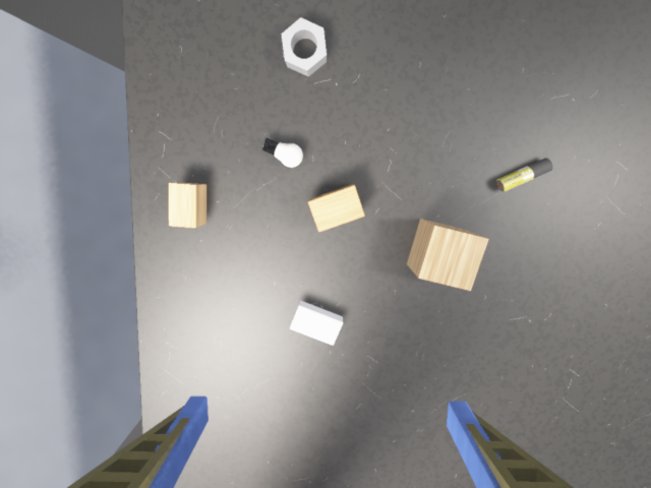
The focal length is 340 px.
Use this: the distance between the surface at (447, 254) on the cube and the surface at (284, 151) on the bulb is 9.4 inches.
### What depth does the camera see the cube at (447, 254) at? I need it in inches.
16.4

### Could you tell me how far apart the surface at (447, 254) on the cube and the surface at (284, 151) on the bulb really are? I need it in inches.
9.4

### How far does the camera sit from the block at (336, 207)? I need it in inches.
16.8

